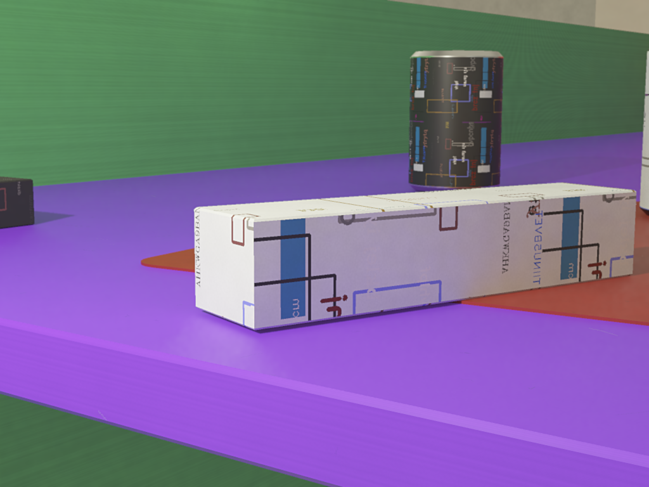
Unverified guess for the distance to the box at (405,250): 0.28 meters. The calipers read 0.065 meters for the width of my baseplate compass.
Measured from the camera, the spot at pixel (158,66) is 0.973 meters away.
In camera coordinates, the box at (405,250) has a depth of 0.381 meters.
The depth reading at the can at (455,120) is 0.801 meters.
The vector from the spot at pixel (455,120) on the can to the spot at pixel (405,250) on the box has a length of 0.437 meters.
